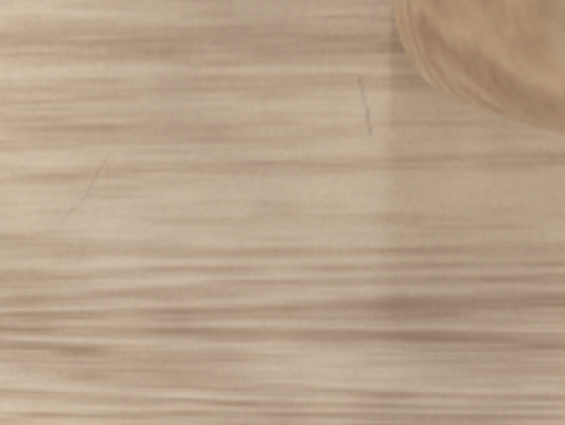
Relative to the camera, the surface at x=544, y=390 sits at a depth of 107 millimeters.
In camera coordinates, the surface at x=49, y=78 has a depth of 96 millimeters.
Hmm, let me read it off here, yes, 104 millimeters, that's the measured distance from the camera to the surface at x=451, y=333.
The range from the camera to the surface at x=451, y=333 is 104 millimeters.
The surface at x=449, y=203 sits 97 millimeters from the camera.
